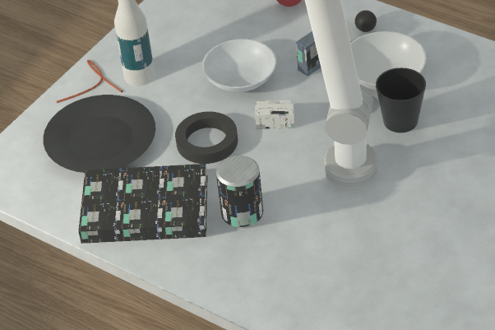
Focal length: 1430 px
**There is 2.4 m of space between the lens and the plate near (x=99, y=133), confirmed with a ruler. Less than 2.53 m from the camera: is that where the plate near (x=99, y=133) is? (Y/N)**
Y

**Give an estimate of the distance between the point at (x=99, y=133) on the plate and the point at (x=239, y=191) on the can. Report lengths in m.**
0.34 m

